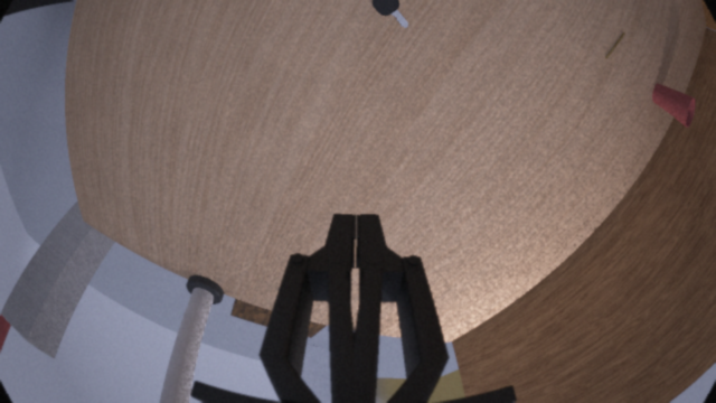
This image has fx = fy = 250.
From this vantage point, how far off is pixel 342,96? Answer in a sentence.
The z-distance from the camera to pixel 342,96 is 25.5 cm.
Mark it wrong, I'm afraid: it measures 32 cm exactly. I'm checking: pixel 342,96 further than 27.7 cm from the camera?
yes
